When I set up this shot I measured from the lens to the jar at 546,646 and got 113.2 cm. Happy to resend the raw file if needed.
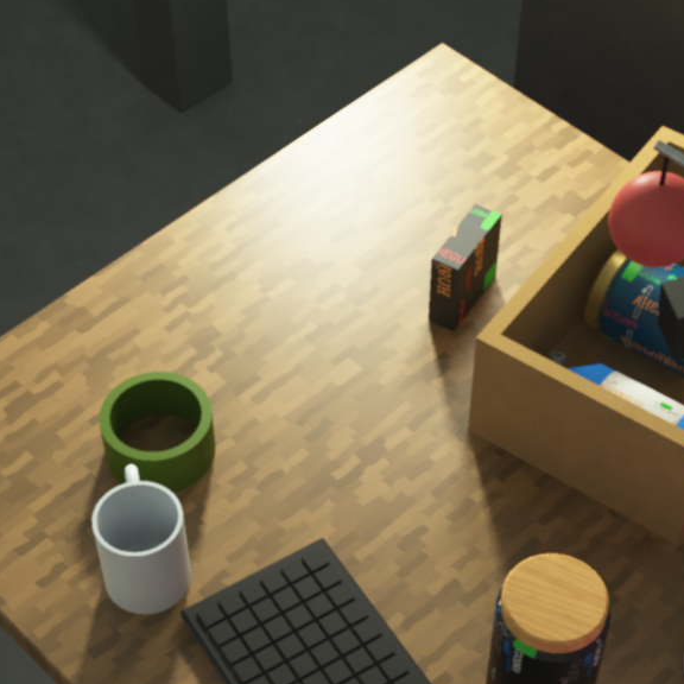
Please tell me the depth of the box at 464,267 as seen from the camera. 144.4 cm
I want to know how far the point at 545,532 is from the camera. 135.5 cm
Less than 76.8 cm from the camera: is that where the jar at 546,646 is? no
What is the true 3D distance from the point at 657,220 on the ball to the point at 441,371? 48.9 cm
